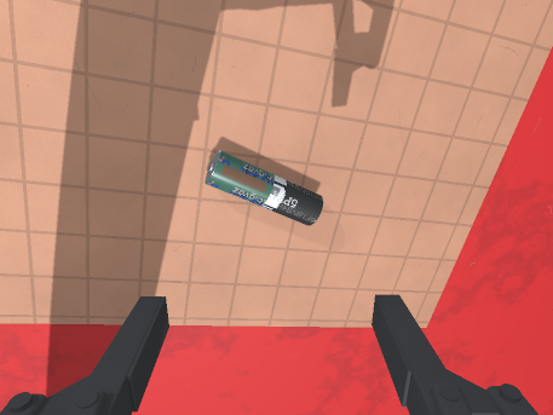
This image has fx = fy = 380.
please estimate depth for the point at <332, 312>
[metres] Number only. 0.299
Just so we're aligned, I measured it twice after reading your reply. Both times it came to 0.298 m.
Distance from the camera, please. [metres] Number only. 0.298
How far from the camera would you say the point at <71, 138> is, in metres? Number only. 0.208
